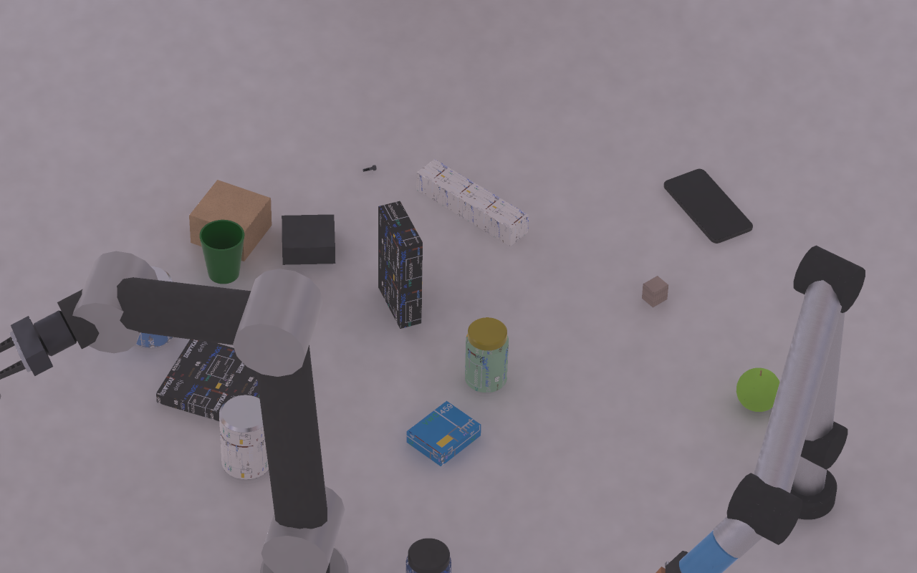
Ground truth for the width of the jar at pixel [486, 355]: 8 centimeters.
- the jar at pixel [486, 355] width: 8 centimeters.
